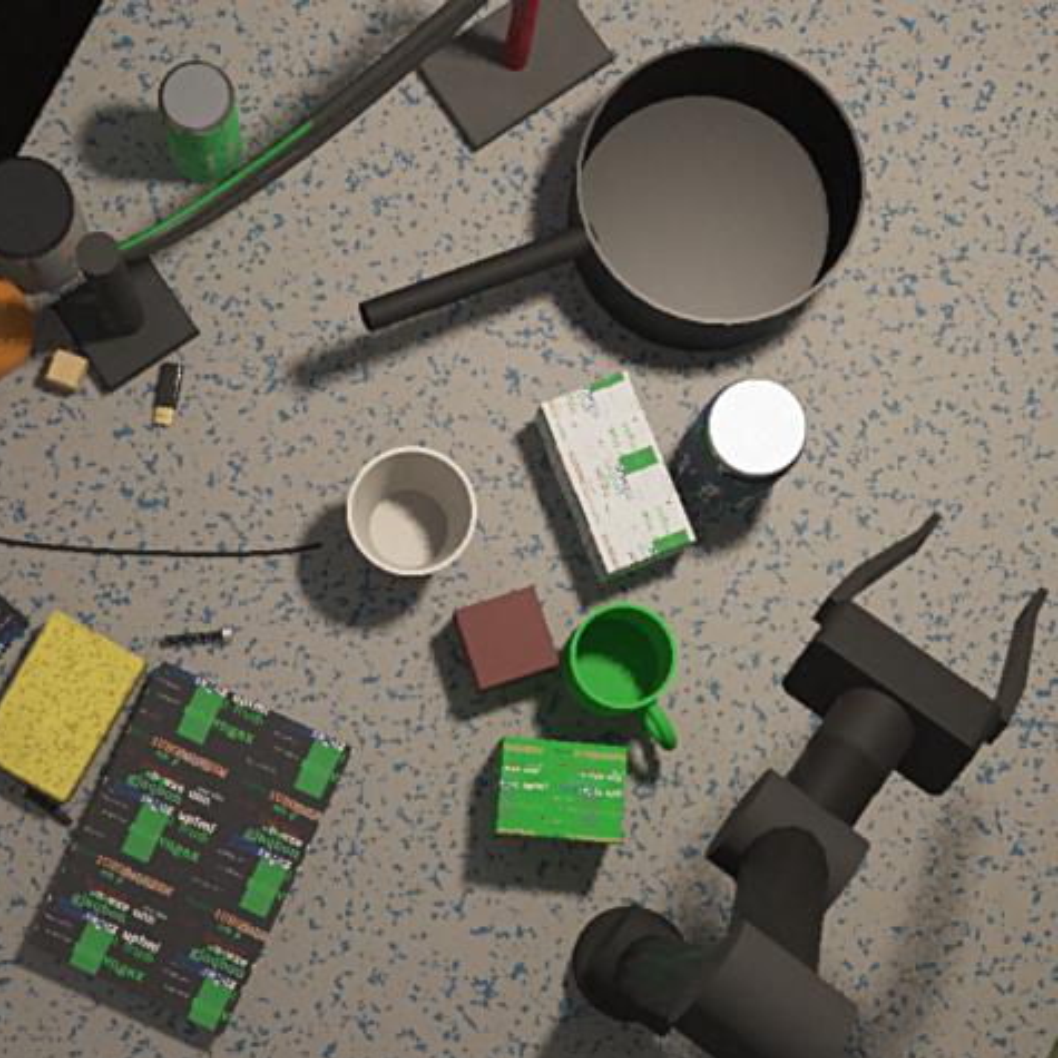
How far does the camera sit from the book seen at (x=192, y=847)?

181cm

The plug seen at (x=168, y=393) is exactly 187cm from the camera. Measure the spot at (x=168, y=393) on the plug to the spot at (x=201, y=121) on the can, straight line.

21cm

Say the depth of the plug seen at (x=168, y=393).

187cm

